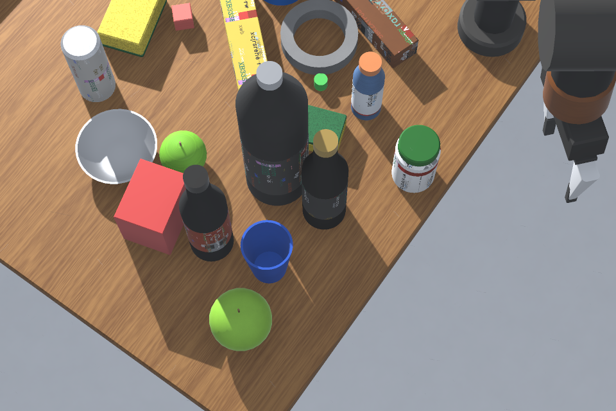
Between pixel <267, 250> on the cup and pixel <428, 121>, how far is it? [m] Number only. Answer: 0.3
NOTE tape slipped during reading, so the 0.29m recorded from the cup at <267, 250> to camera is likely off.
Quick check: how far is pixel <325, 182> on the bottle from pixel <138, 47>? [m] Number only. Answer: 0.39
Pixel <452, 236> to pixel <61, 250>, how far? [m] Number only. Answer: 1.19
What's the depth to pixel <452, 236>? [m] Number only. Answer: 2.54
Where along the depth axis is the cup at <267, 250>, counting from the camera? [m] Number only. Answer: 1.54
